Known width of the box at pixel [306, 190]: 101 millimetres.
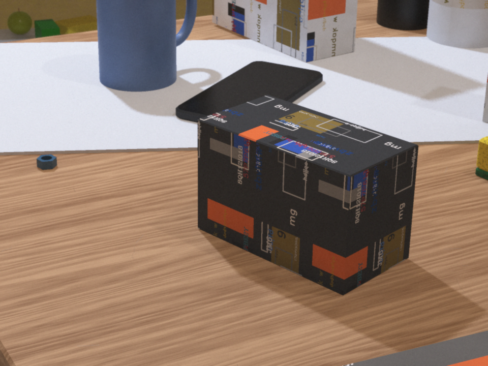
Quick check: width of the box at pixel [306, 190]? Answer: 101 millimetres
